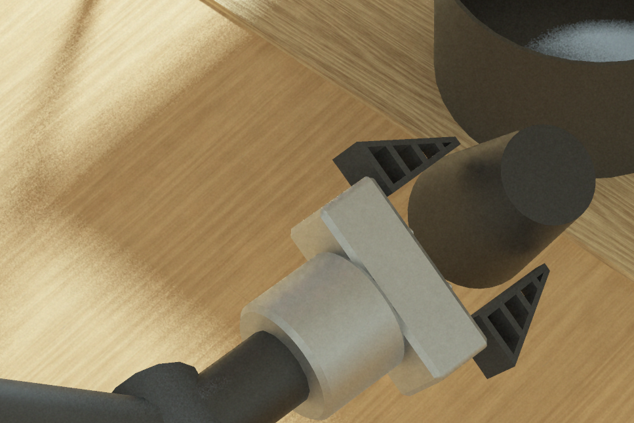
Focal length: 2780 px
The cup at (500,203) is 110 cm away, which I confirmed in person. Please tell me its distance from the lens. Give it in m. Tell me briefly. It's 1.1 m away.
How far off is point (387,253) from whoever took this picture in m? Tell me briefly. 1.09 m.
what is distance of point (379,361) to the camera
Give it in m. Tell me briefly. The depth is 1.08 m.
